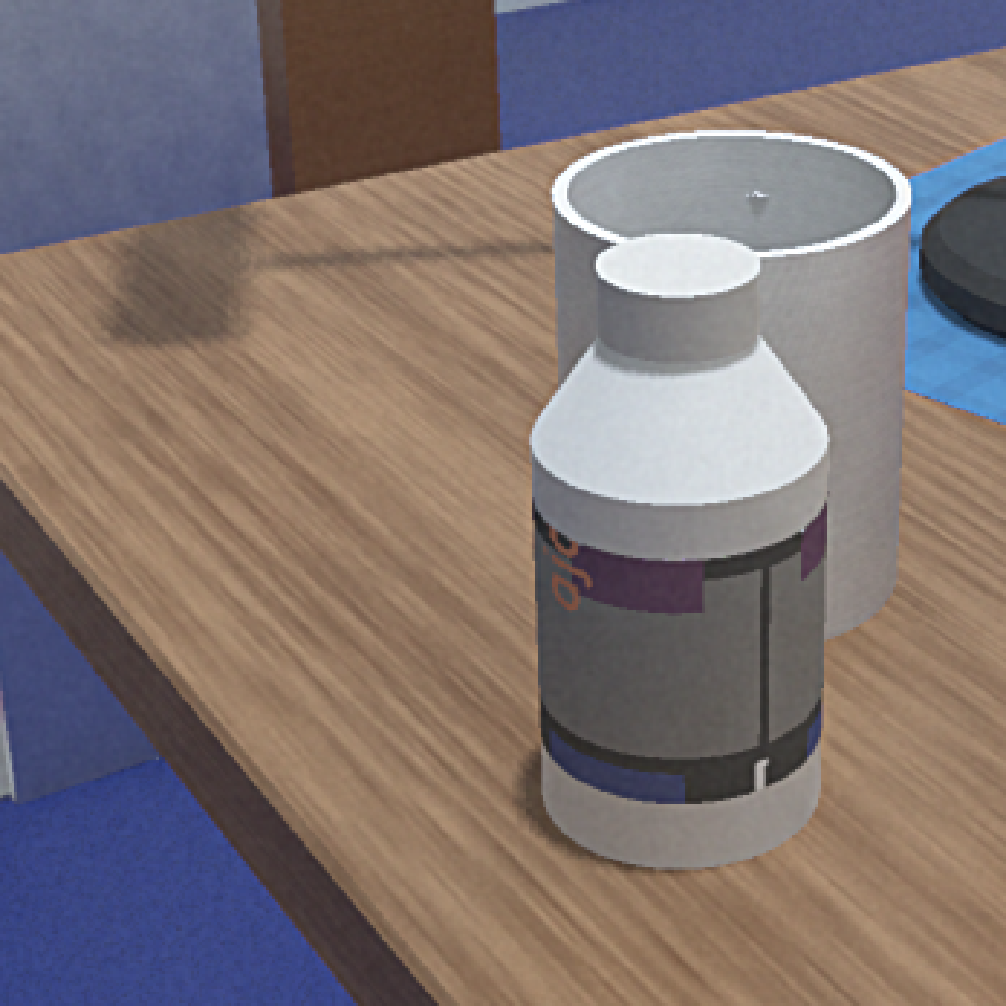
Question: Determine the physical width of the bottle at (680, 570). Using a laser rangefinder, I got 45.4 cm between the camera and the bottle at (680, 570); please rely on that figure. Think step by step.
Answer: Distance = 45.4 cm (as stated)
Edges: (536, 552), (825, 552)
Apparent span = 825 - 536 = 289 px
Focal length ≈ 2440 px
True span = distance × apparent span / focal length = 45.4 × 289 / 2440 = 5.4 cm
